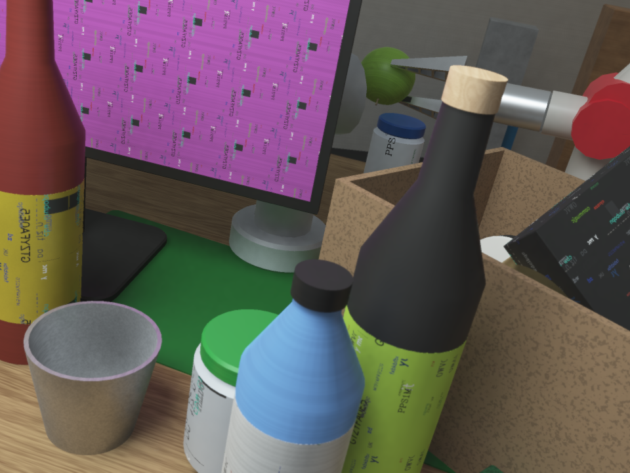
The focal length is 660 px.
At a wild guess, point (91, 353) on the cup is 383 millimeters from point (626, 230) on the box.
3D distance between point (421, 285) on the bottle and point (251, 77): 288 millimeters
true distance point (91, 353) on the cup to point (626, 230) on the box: 400 millimeters
